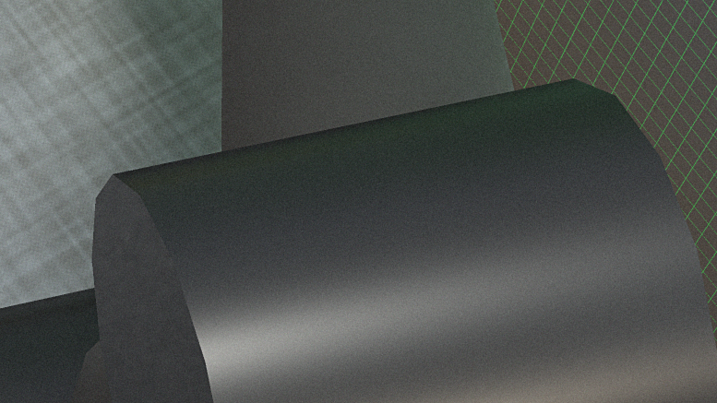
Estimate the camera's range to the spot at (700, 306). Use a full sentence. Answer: The spot at (700, 306) sits 19.4 inches from the camera.
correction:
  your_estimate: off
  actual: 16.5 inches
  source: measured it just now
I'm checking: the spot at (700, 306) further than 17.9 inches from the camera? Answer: Nope.
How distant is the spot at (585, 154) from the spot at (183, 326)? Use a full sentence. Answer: A straight line from the spot at (183, 326) to the spot at (585, 154) would be 2.6 inches long.
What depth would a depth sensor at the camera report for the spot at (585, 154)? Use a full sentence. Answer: The spot at (585, 154) sits 16.7 inches from the camera.
